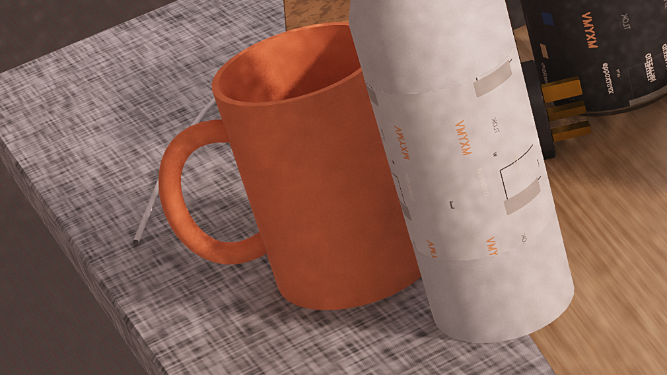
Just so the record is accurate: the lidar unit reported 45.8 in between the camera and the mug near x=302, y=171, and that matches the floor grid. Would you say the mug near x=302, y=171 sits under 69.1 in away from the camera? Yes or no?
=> Yes
